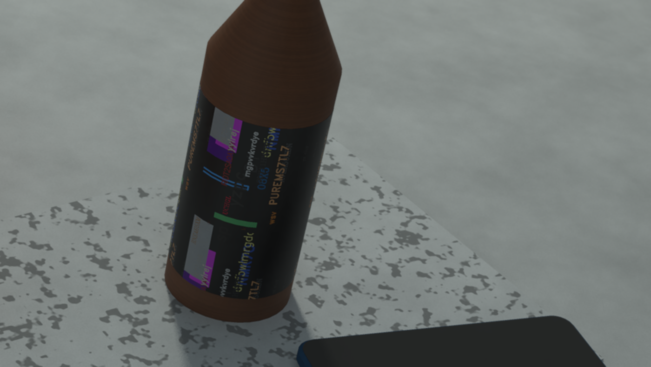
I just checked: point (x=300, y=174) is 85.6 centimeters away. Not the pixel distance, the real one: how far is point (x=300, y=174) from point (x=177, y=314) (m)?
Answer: 0.1m
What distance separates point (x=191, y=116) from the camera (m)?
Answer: 1.059m
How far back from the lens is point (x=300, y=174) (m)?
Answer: 0.856m
